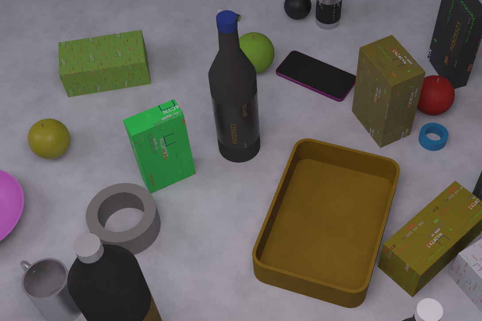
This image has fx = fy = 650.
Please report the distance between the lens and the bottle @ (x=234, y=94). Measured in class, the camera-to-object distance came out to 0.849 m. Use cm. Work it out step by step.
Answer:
Distance ≈ 84.9 cm (your figure)
So the depth is 84.9 cm.
